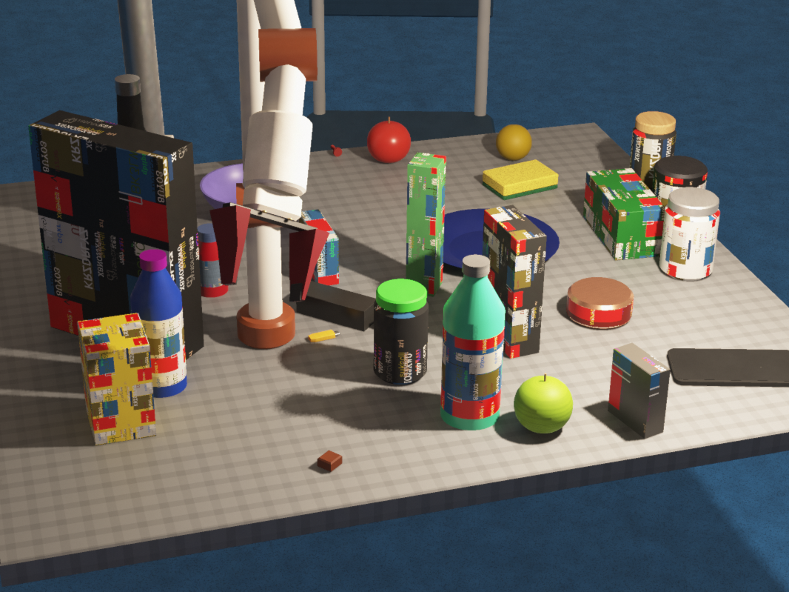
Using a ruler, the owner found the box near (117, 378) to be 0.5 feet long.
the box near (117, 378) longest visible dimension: 0.5 feet
